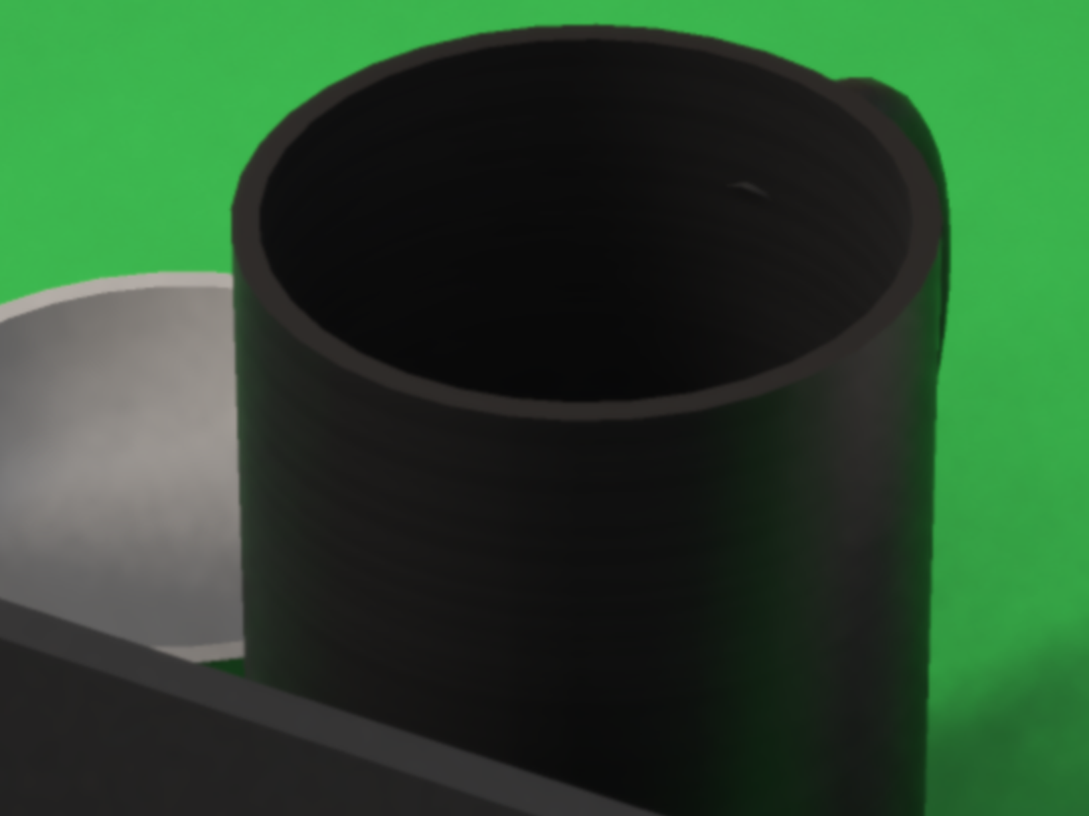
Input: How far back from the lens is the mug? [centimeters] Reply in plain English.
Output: I'd estimate 81 centimetres.
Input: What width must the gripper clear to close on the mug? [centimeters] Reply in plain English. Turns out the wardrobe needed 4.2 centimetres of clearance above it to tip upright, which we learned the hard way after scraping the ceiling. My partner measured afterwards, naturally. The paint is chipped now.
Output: Approximately 7.3 centimetres.
